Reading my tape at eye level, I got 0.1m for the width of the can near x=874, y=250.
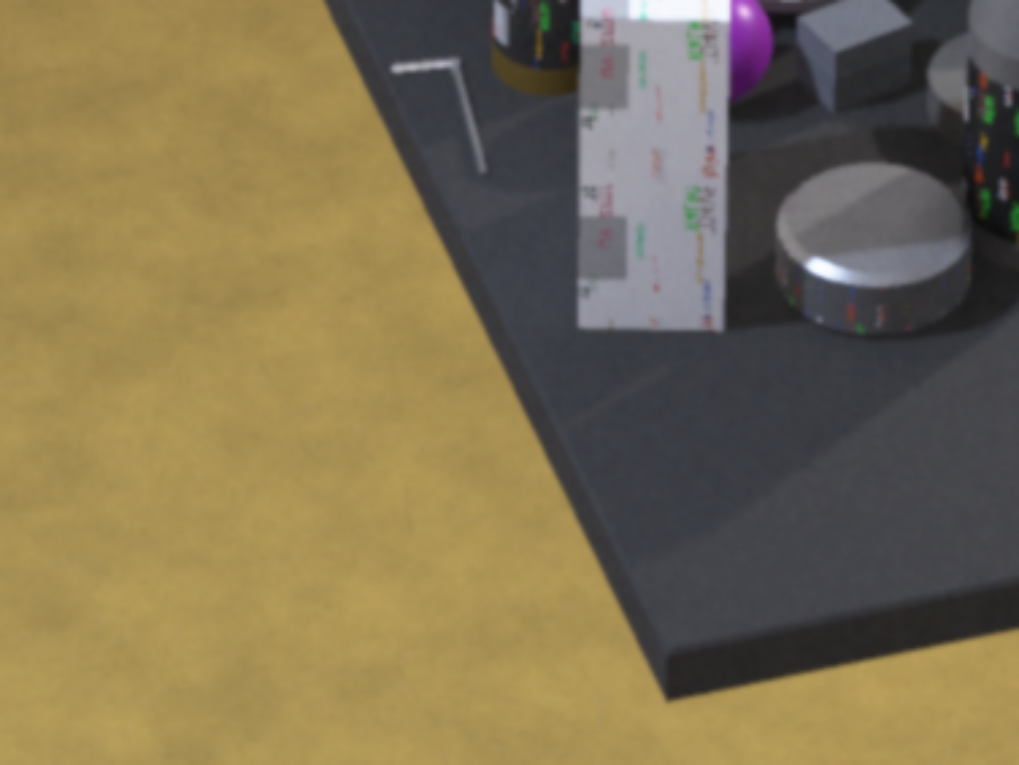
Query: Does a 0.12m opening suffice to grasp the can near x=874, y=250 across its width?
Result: yes
